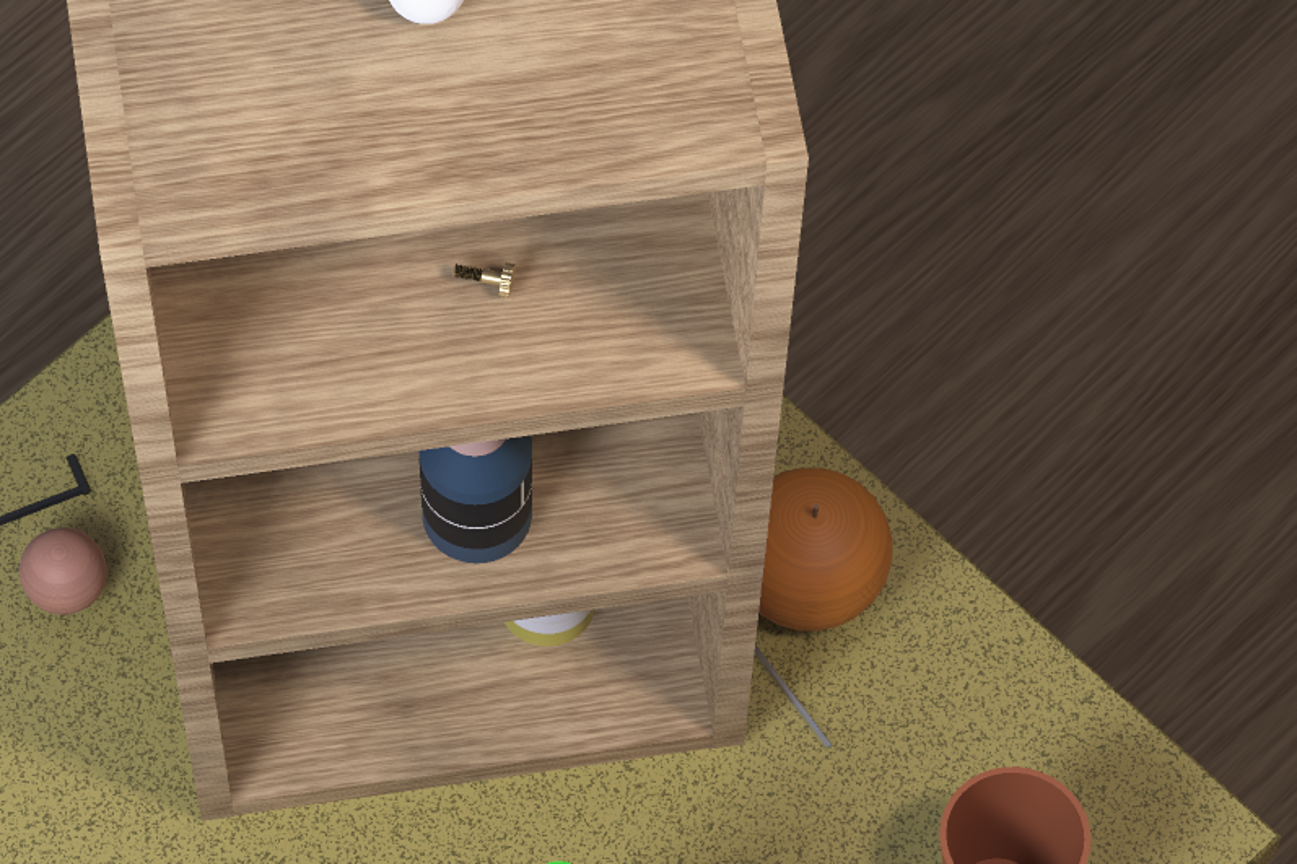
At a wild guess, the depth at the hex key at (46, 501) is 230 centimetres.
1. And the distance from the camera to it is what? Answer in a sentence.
The camera is separated from the hex key at (46, 501) by 224 centimetres.
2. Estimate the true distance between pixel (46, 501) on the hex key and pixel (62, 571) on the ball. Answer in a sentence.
The 3D distance between pixel (46, 501) on the hex key and pixel (62, 571) on the ball comes to 7 centimetres.
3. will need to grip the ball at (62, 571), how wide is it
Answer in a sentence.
For the ball at (62, 571), the width is 4 centimetres.
